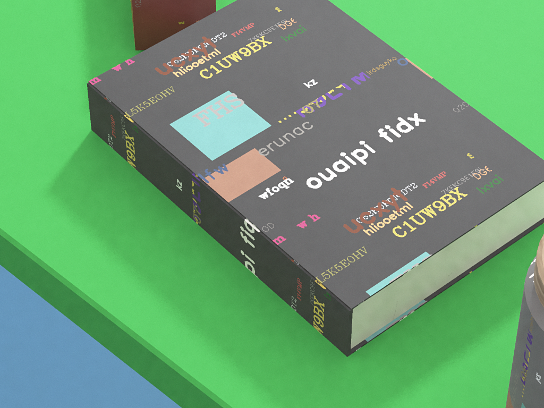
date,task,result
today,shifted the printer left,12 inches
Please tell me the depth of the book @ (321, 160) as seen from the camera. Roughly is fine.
36 inches

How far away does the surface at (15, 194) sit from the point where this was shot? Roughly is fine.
37 inches

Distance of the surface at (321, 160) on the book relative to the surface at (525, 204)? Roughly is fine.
4 inches

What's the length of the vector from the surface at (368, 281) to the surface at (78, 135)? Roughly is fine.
8 inches

